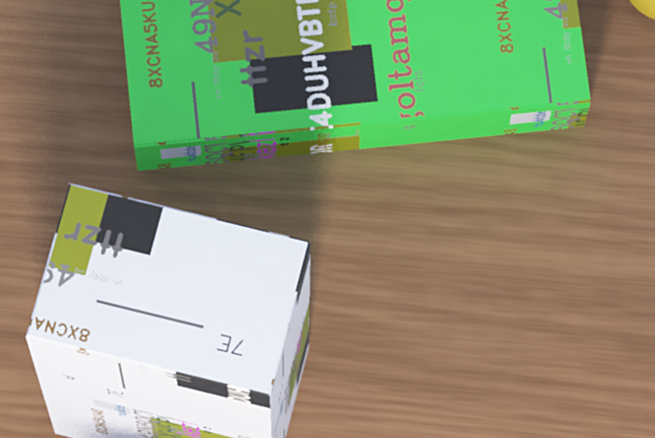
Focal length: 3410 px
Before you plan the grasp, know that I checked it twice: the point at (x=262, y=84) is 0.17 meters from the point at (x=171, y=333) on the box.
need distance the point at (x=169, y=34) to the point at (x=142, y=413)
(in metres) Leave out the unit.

0.16

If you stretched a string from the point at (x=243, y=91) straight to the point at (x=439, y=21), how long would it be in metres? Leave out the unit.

0.08

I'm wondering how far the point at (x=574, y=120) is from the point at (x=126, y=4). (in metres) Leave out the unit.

0.17

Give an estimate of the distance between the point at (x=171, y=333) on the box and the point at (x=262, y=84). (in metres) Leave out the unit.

0.17

